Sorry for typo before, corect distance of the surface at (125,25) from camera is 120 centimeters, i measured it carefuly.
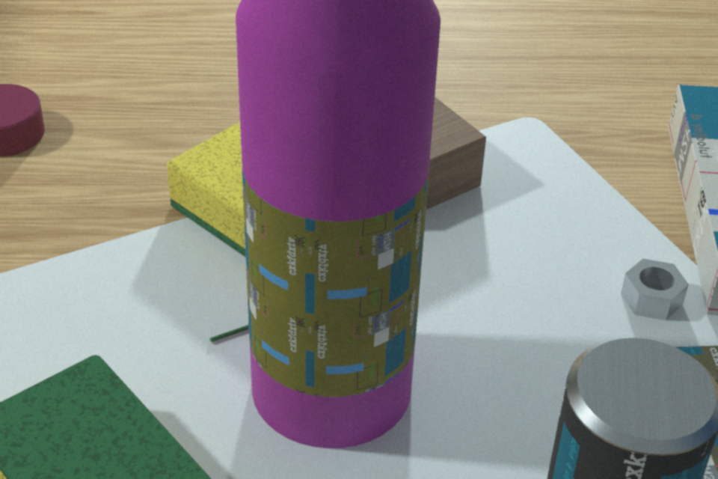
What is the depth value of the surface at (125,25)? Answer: 120 centimeters
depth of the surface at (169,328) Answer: 88.8 centimeters
